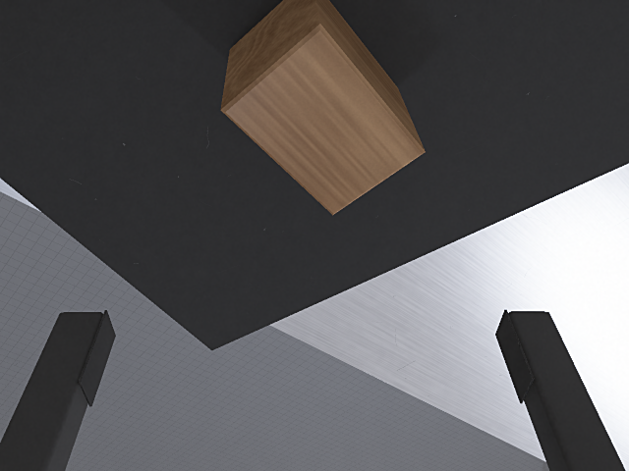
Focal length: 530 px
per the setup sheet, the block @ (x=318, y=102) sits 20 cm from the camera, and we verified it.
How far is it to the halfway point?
10 cm
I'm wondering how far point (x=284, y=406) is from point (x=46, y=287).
97 cm
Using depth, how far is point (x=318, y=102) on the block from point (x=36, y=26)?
13.9 cm
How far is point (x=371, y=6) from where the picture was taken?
24.1 cm
